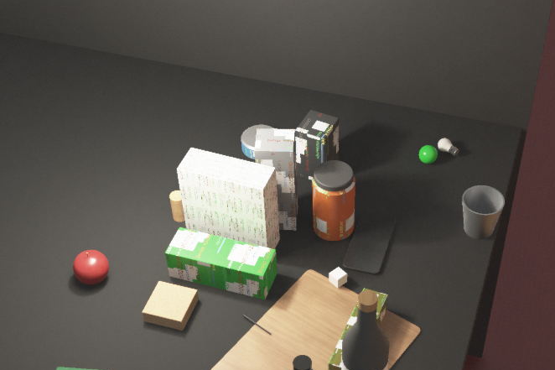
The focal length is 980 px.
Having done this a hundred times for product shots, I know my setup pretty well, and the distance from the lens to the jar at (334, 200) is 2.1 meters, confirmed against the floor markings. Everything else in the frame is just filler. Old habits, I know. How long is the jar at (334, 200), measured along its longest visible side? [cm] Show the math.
Distance from the camera = 210.0 cm (from the question)
Endpoints: (334, 160), (334, 240)
Size in pixels = 240 - 160 = 80 px
Real size = distance from the camera * size in pixels / focal length = 210.0 * 80 / 980 = 17.1 cm
